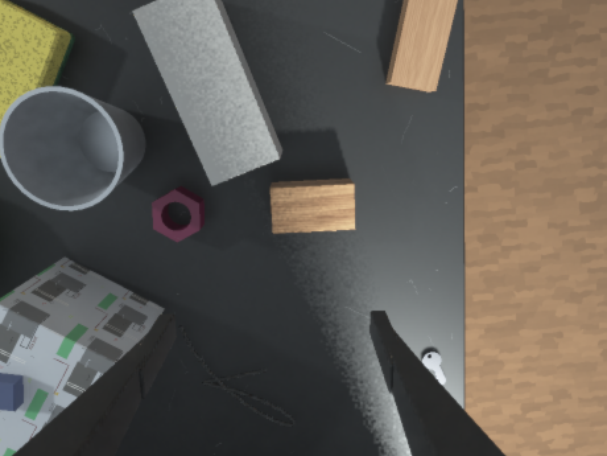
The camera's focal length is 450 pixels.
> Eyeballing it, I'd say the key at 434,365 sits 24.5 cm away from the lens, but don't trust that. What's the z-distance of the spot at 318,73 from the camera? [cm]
Around 36.6 cm
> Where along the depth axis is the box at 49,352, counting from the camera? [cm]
Around 31.8 cm
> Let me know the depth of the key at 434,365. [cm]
Around 43.2 cm
